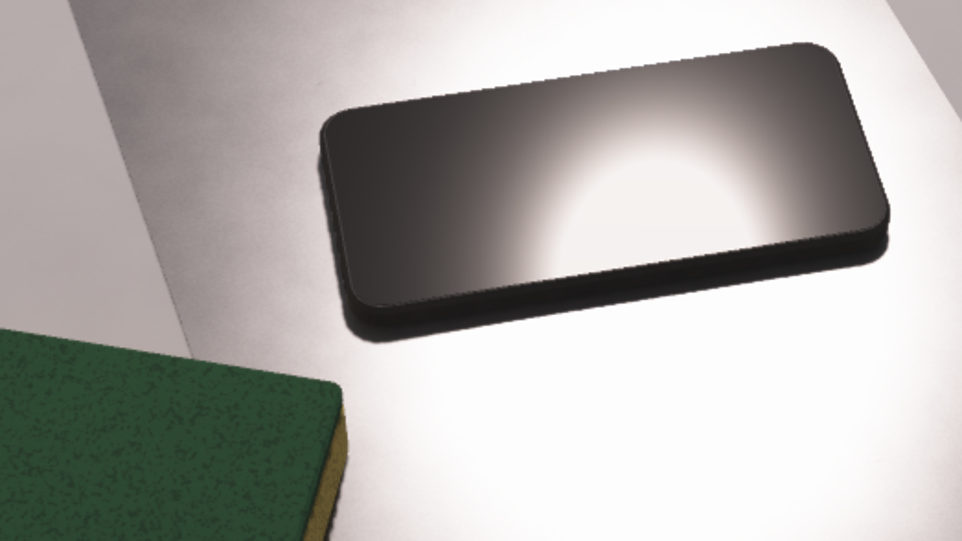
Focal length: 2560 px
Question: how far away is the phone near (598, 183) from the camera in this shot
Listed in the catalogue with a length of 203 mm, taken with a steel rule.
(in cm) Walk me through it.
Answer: Real span = 20.3 cm (from the question)
Edge pixels: (333, 222), (865, 137)
Apparent span = sqrt((865 - 333)^2 + (222 - 137)^2) = 539 px
Depth = focal length * real span / apparent span = 2560 * 20.3 / 539 = 96.4 cm
